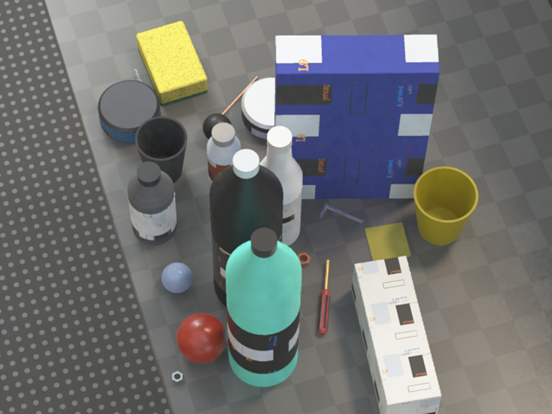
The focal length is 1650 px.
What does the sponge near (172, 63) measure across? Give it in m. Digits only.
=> 0.07
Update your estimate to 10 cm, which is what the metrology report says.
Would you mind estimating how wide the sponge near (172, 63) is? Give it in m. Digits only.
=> 0.1
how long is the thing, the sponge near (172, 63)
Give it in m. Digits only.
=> 0.15
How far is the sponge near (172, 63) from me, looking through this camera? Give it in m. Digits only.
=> 3.12
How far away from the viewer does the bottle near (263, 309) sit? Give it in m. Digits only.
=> 2.58
